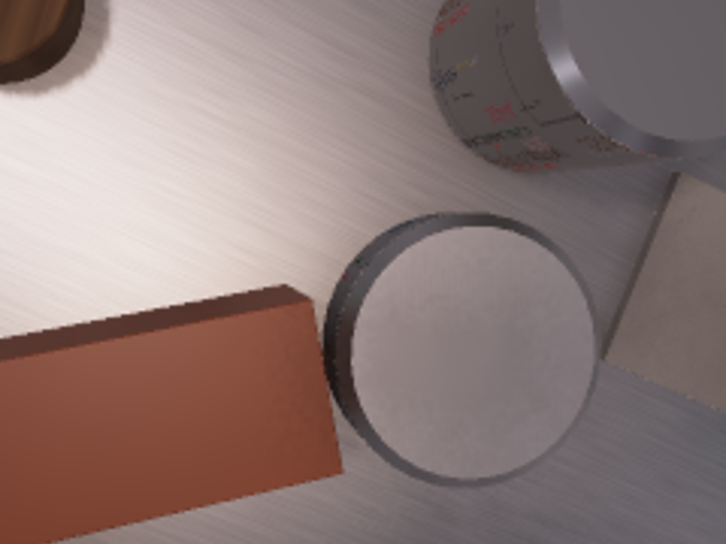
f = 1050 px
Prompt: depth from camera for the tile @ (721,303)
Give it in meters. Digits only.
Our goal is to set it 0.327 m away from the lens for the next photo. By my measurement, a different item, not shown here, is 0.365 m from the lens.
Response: 0.362

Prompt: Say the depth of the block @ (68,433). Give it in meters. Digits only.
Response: 0.269

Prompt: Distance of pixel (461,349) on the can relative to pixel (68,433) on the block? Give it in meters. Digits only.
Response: 0.115

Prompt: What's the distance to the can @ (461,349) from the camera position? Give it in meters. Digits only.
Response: 0.315

